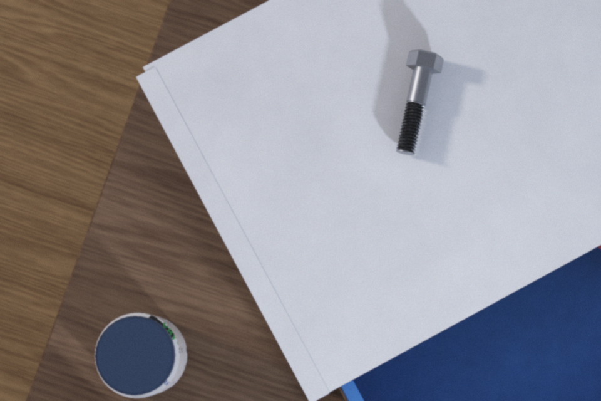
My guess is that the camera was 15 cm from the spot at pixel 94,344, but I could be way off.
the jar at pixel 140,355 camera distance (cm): 121.5
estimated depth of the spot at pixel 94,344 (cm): 132.7
